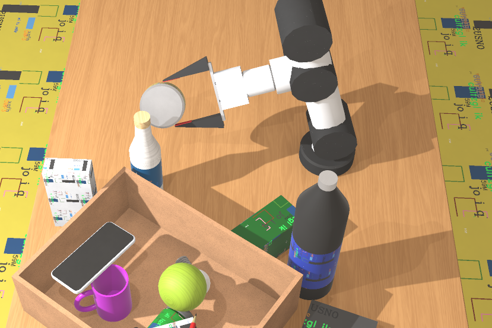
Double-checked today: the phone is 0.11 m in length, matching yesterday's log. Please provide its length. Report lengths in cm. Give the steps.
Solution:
True span ≈ 11.0 cm (given)
There's nothing to calculate: the length is 11.0 cm.
